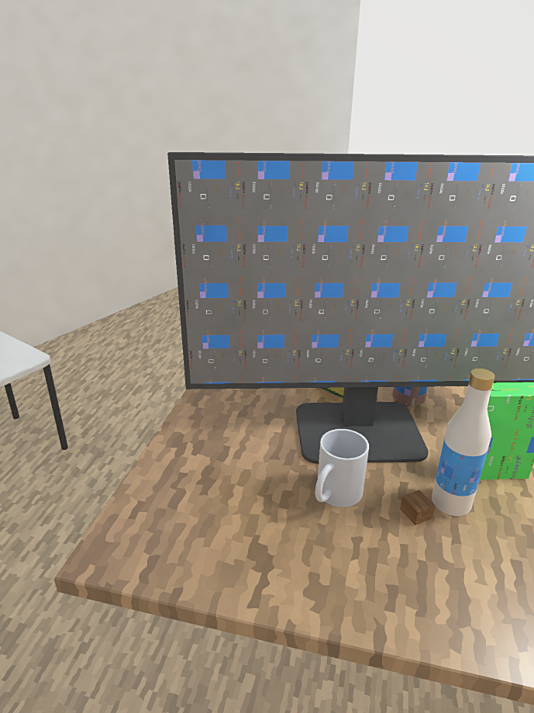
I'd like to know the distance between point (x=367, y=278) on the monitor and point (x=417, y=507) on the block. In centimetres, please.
about 35cm
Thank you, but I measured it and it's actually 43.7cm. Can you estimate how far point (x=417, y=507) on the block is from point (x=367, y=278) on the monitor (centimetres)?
43.7cm
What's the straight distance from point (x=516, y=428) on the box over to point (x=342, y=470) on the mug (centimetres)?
about 35.3cm
